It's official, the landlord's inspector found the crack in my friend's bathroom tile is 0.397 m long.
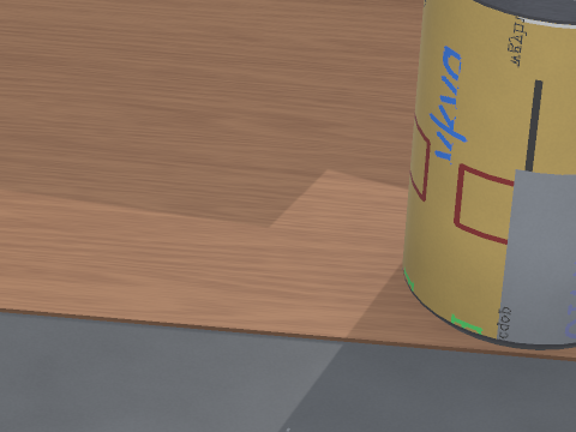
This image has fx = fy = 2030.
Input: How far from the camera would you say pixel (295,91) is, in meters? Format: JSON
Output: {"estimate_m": 0.689}
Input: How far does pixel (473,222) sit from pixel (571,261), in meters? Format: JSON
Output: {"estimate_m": 0.029}
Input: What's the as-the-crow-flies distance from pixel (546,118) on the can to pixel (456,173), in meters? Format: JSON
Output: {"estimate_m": 0.034}
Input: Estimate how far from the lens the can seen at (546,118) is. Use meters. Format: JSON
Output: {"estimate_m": 0.524}
